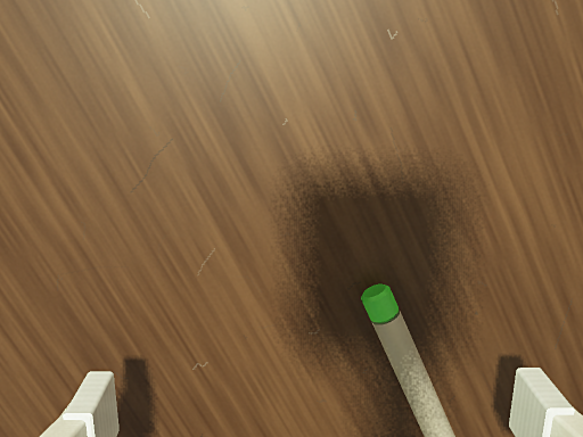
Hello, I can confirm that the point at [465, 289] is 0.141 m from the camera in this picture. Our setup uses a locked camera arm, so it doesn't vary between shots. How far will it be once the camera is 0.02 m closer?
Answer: That would be 0.121 m.
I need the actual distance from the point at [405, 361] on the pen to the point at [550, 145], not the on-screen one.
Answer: From the point at [405, 361] on the pen to the point at [550, 145] it is 0.062 m.
